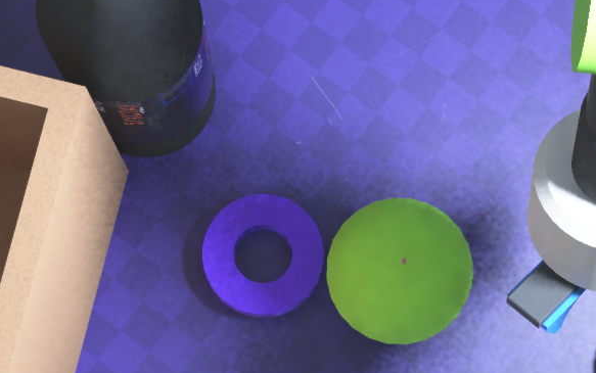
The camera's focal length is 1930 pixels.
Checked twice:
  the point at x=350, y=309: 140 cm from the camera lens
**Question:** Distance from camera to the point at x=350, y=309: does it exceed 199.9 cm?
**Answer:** Nope

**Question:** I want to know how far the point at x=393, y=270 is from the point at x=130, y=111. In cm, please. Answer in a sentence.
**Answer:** It comes to 22.2 cm.

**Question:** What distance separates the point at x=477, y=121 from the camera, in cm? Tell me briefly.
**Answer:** 149.7 cm from the camera.

